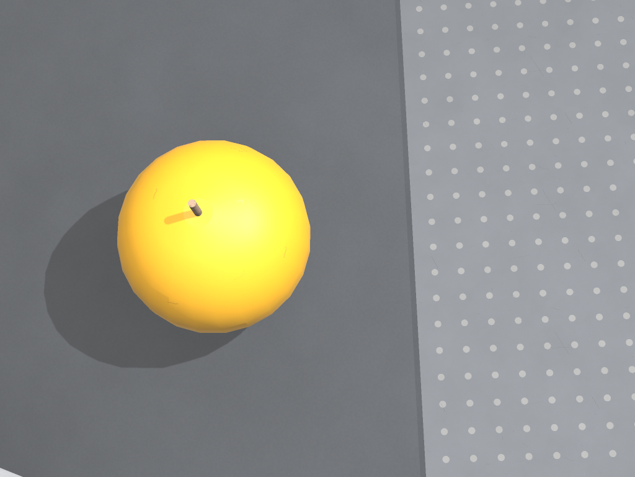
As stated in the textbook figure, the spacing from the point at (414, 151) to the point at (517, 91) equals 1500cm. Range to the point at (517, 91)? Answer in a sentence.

It's 127.7cm away.

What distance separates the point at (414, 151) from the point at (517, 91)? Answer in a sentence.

About 14.3cm, going by the photo. Is 1500cm a typo?

